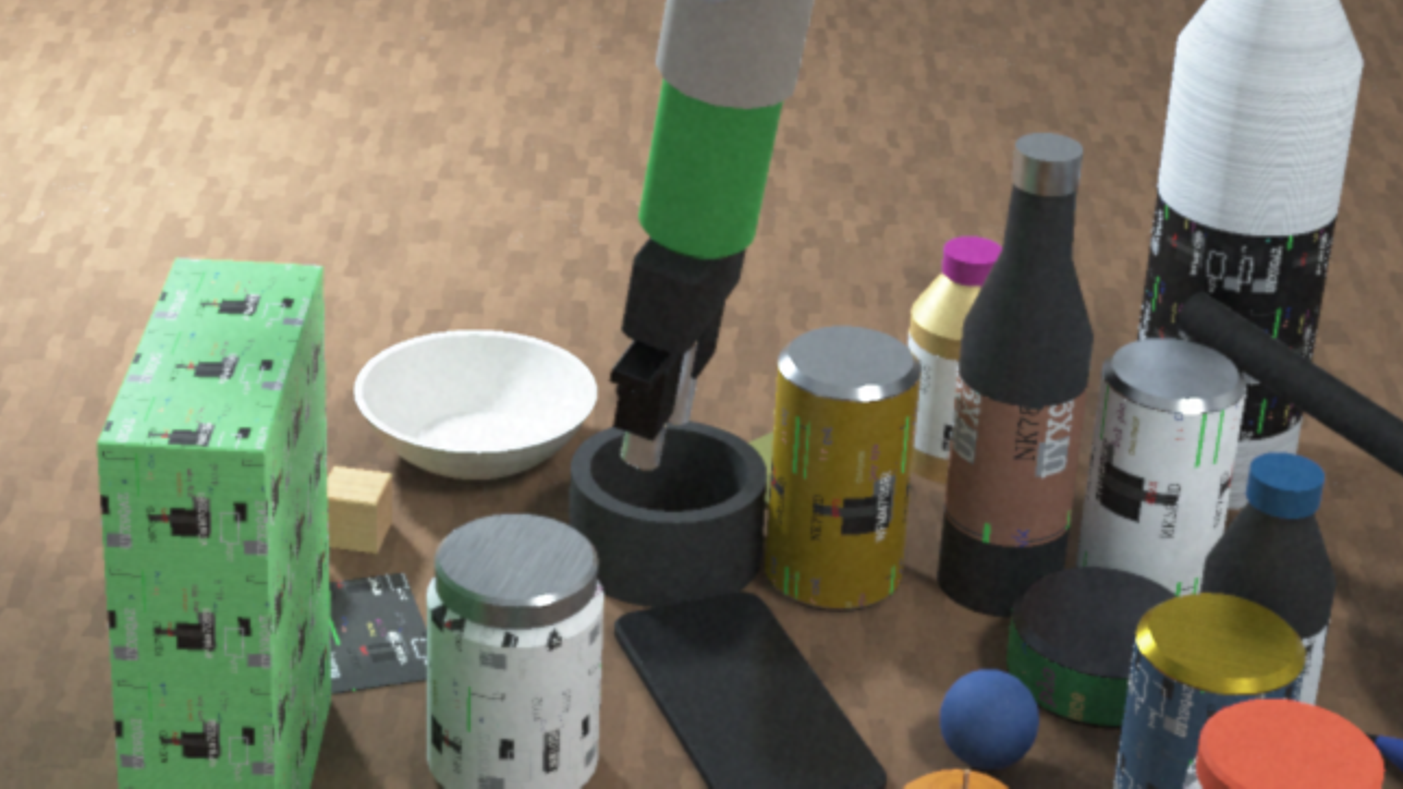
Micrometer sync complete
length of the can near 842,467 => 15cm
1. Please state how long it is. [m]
0.15 metres
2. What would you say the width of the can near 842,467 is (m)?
0.07 metres
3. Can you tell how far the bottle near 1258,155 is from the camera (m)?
1.46 metres
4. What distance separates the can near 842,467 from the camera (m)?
1.41 metres
